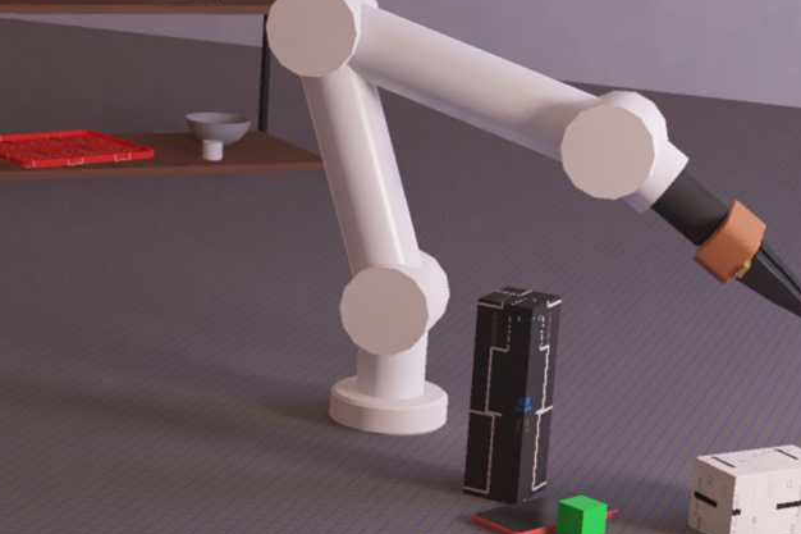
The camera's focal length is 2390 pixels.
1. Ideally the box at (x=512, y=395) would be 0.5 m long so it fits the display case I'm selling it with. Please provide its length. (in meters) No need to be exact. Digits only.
0.2
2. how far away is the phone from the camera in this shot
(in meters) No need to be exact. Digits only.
2.4
